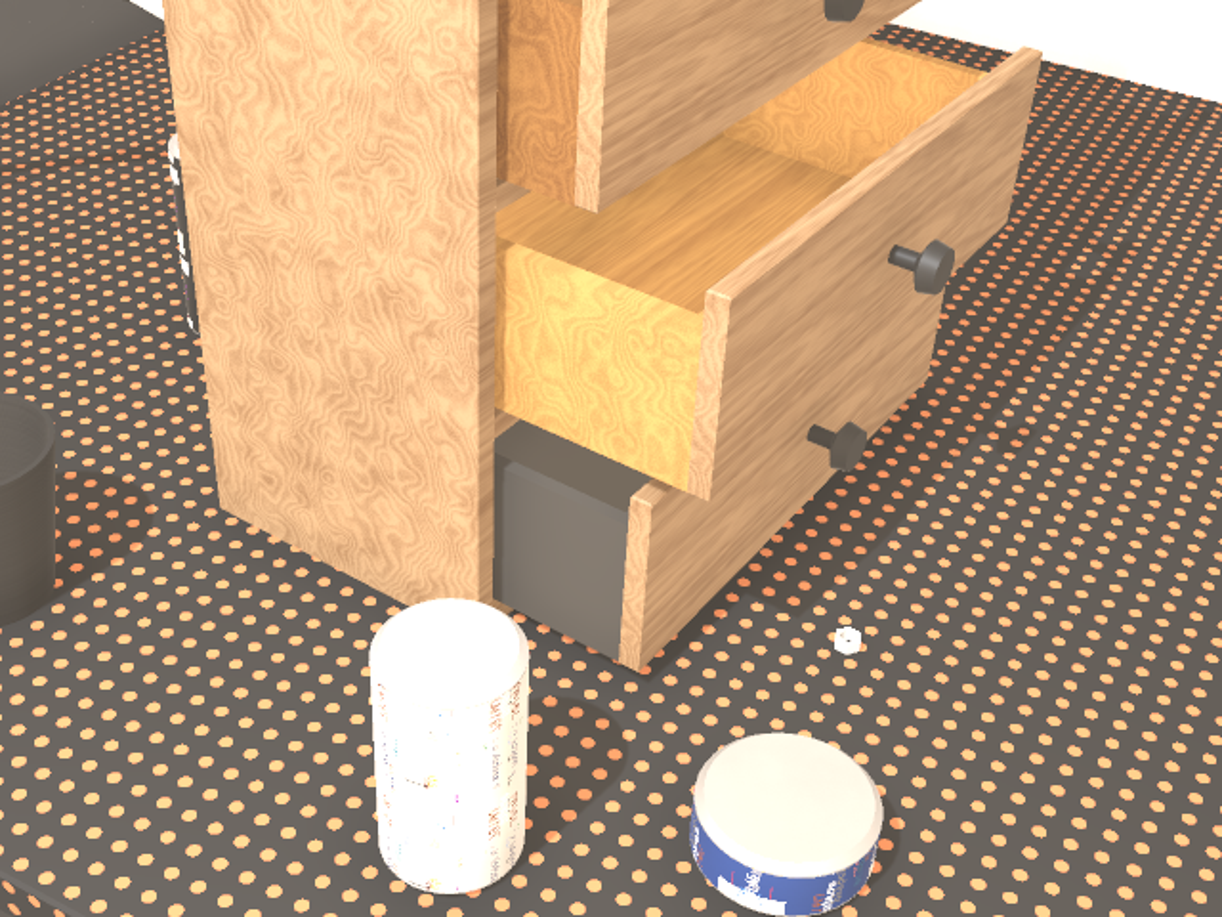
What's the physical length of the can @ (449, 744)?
13.2 cm

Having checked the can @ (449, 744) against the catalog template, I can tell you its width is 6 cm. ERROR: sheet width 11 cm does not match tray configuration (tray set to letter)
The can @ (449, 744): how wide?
6 cm

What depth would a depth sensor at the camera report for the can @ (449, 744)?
64.8 cm

